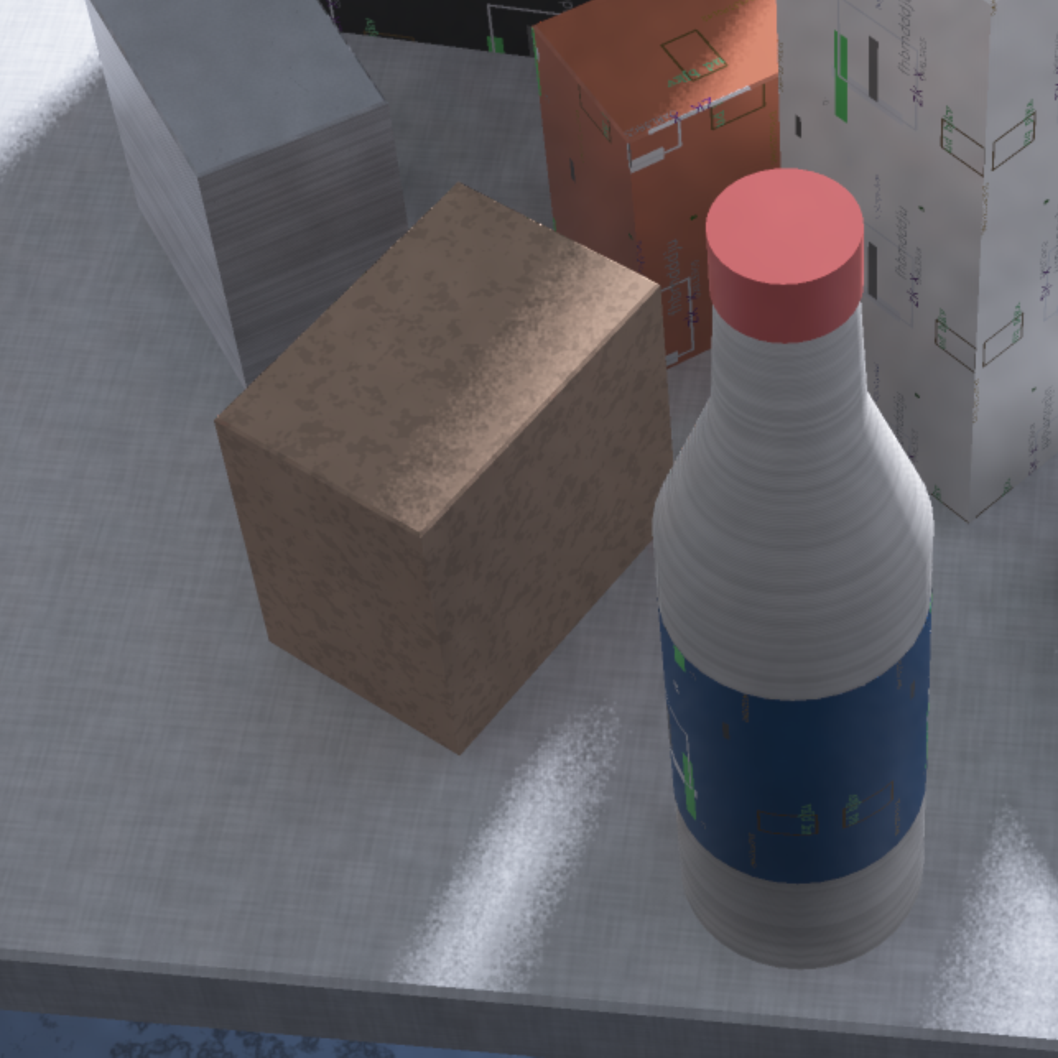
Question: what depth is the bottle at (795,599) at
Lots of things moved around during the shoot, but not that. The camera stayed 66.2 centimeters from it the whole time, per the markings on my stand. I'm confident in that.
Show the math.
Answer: Distance from the camera = 66.2 cm (given)
No estimate is needed, so the answer is 66.2 cm.
